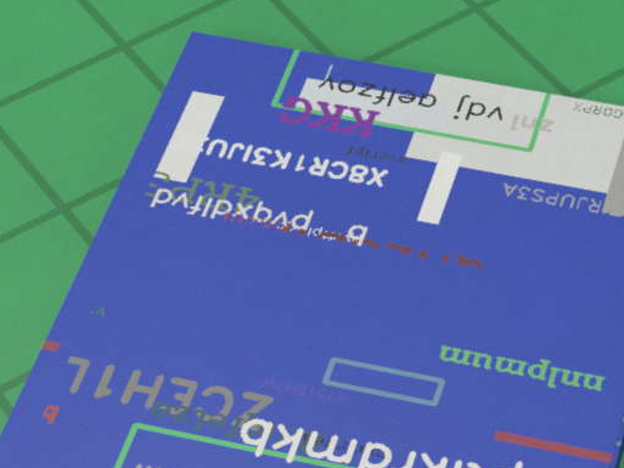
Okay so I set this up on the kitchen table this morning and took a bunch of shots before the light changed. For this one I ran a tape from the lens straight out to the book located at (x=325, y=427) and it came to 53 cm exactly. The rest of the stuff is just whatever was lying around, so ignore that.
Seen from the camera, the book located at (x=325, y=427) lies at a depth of 53 cm.
